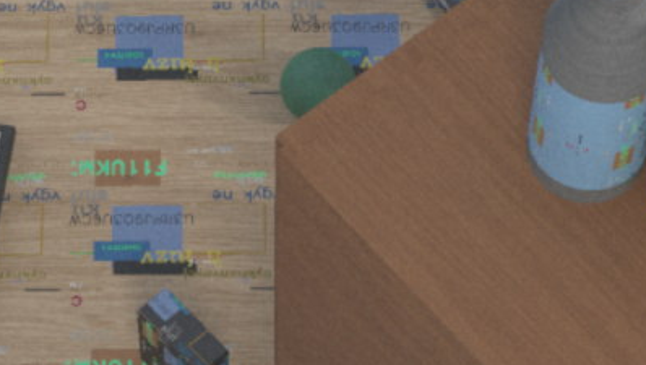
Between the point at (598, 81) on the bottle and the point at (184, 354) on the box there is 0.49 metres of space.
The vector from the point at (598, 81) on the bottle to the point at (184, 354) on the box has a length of 0.49 metres.
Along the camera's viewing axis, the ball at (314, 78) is 1.7 metres out.
